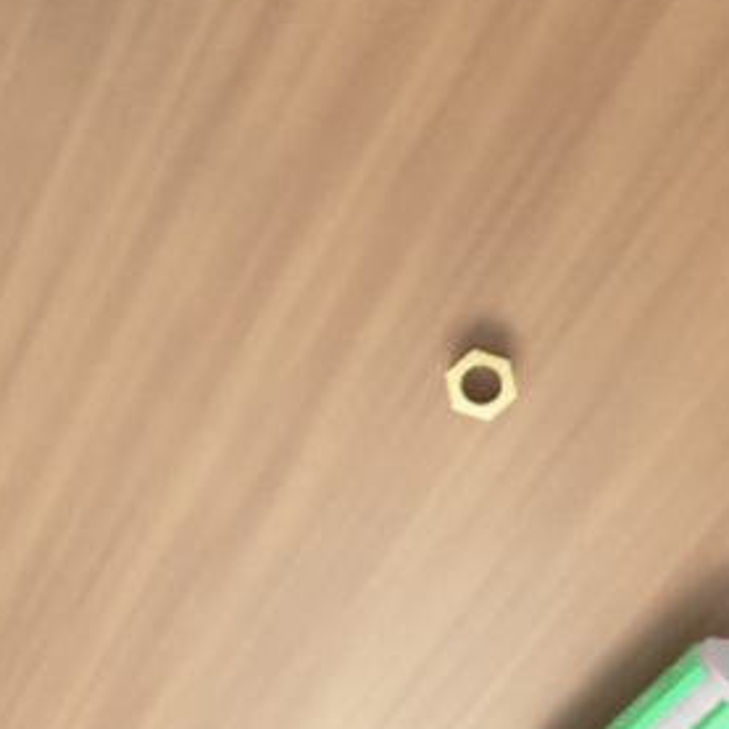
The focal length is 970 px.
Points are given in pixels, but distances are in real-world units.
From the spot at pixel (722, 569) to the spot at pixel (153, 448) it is 9.6 cm.
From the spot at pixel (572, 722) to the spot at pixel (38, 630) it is 9.8 cm.
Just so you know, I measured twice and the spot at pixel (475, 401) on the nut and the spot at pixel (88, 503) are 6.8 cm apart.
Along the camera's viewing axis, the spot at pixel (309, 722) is 17.3 cm out.
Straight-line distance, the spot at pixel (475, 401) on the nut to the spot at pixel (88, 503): 6.8 cm.
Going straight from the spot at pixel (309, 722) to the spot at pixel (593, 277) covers 9.4 cm.
